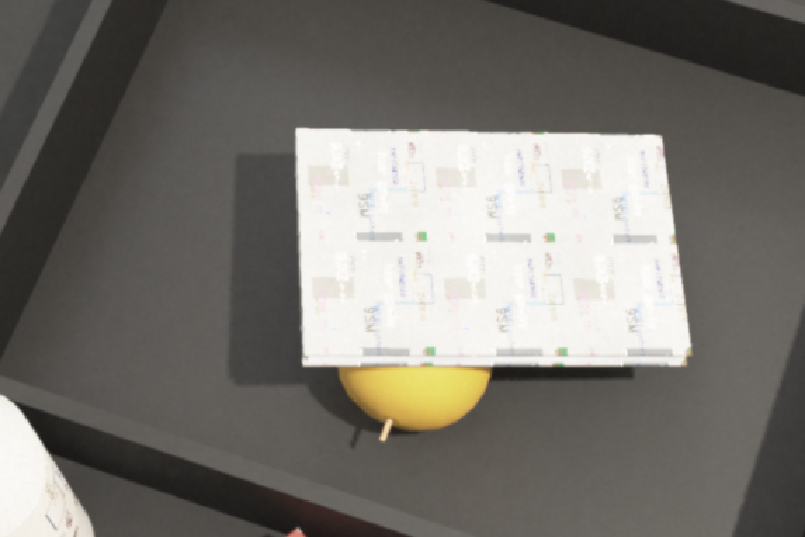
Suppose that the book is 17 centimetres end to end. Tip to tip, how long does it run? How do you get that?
Actual size = 17.0 cm (as stated)
Answer: 17.0 cm
